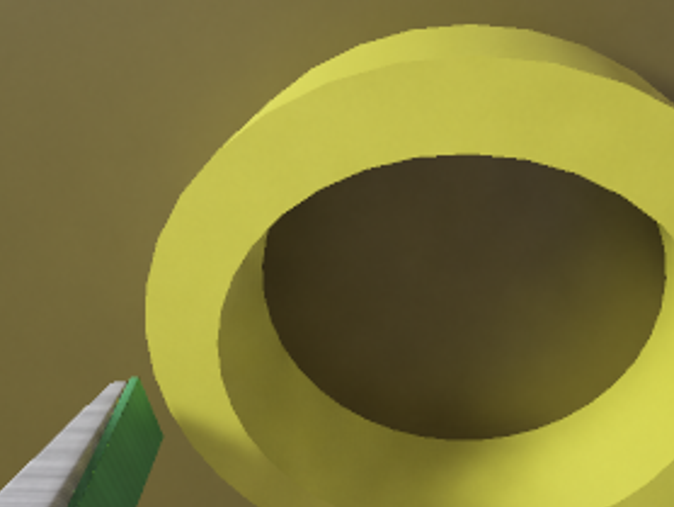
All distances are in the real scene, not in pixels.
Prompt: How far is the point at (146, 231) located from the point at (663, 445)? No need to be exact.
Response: 10 cm

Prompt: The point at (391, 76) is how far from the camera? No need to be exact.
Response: 7 cm

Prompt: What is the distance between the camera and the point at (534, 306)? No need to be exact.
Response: 10 cm

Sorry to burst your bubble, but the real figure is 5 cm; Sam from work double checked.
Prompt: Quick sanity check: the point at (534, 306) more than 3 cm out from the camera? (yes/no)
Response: Yes

